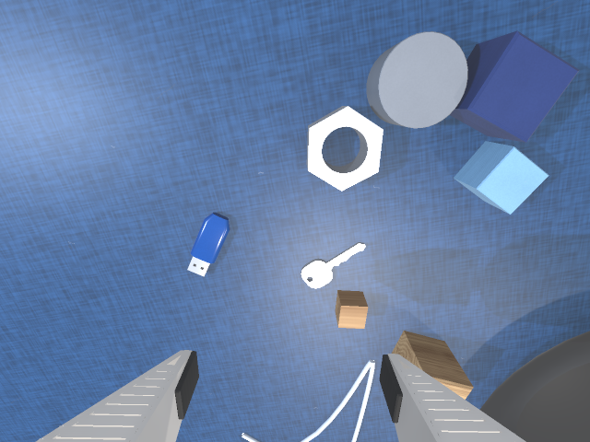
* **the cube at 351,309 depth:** 7.9 inches
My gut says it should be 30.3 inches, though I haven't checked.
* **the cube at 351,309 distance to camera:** 7.9 inches
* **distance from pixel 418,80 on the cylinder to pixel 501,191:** 3 inches
